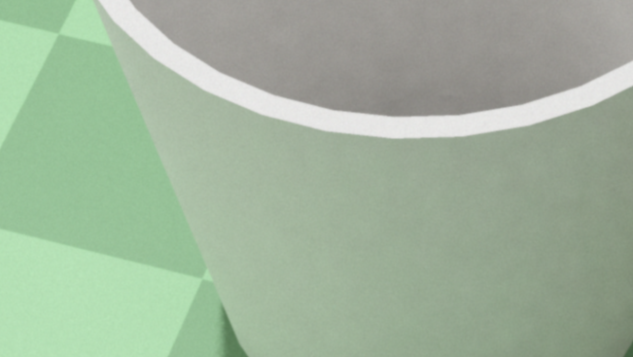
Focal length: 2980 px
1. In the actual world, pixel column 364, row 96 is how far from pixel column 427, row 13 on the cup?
1.7 centimeters
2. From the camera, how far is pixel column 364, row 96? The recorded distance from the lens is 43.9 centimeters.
43.9 centimeters
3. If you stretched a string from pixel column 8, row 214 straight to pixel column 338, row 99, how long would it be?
5.1 centimeters
